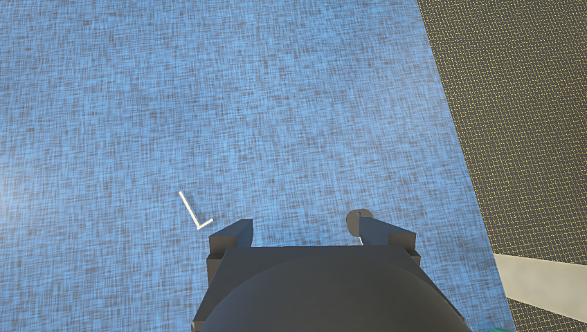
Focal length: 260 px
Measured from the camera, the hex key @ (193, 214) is 22.6 cm away.
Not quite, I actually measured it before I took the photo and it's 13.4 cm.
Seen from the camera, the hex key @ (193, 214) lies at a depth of 13.4 cm.
